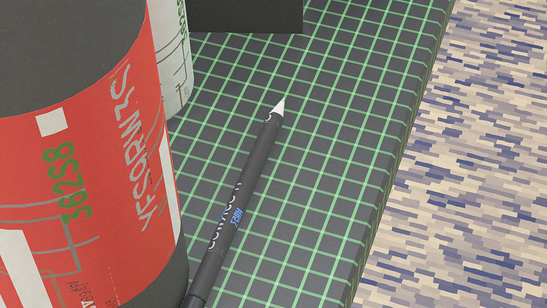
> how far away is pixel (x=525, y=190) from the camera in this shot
about 1605 mm
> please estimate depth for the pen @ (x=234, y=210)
about 424 mm
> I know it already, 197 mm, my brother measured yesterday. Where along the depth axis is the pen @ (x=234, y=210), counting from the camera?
197 mm
